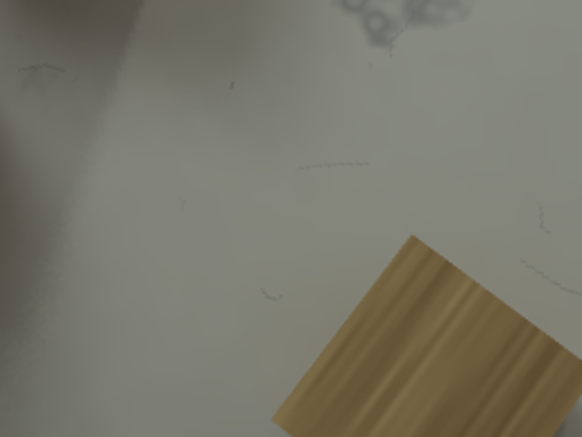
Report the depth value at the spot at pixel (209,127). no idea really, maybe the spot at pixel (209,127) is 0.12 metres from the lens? Around 0.228 metres.
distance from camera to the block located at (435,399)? Approximately 0.181 metres.
